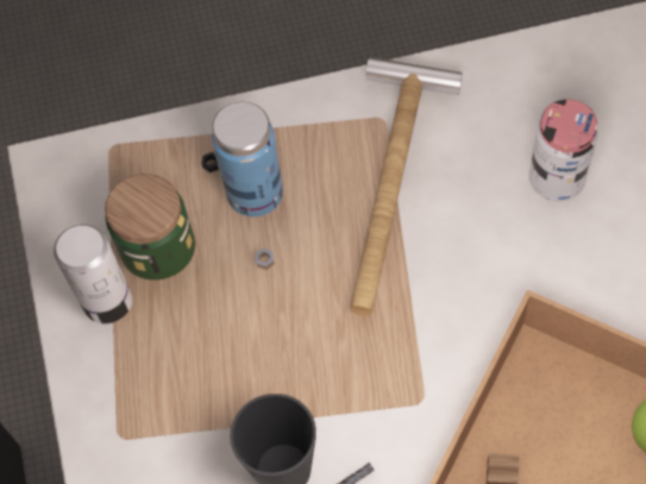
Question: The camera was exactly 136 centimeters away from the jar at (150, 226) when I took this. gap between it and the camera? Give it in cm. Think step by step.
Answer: Distance from the camera = 136.0 cm (given)
No estimate is needed, so the answer is 136.0 cm.
